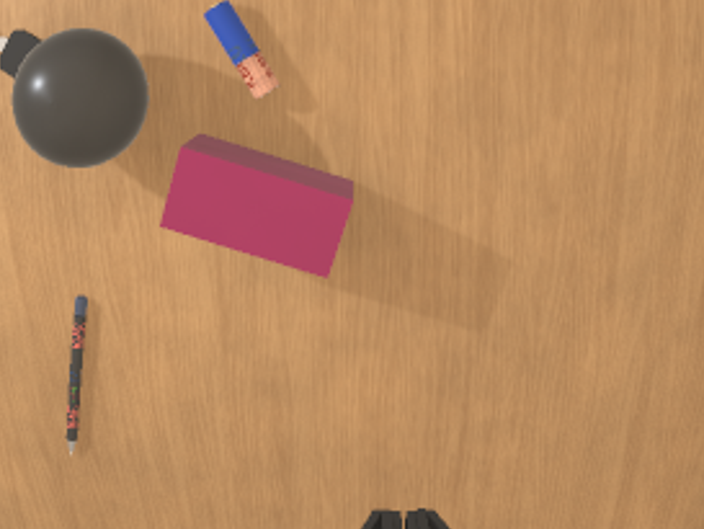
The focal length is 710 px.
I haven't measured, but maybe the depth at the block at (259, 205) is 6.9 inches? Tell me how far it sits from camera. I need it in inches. 12.6
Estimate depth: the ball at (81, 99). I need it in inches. 11.2
